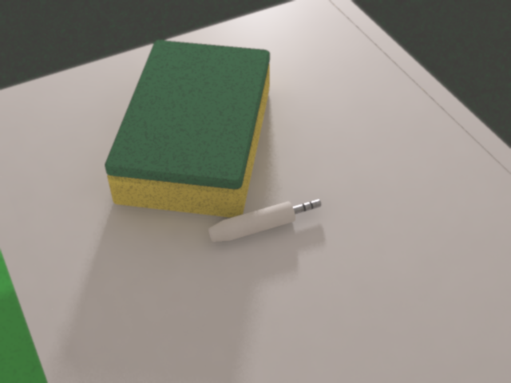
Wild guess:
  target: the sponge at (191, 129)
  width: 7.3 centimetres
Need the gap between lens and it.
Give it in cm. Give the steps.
Actual span ≈ 6.2 cm
Edge pixels: (123, 119), (259, 134)
Apparent span = sqrt((259 - 123)^2 + (134 - 119)^2) = 137 px
Focal length ≈ 710 px
Distance = focal length * actual span / apparent span = 710 * 6.2 / 137 = 32.1 cm
